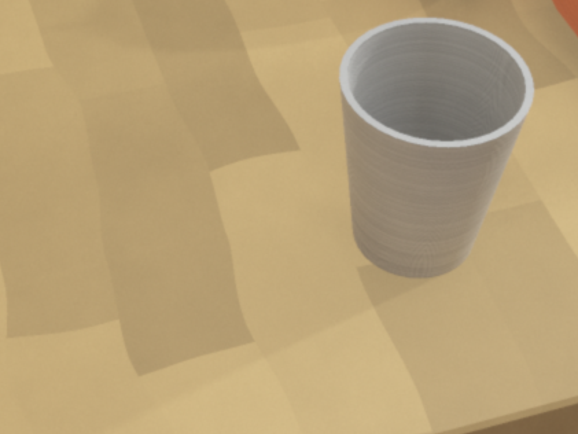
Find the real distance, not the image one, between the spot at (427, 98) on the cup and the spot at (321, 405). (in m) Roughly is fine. About 0.14m
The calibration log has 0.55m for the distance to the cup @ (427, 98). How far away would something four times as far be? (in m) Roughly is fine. 2.2m
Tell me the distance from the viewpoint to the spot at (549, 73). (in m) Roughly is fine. About 0.64m
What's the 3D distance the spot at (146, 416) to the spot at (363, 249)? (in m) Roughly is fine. About 0.12m
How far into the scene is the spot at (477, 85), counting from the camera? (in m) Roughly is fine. About 0.54m
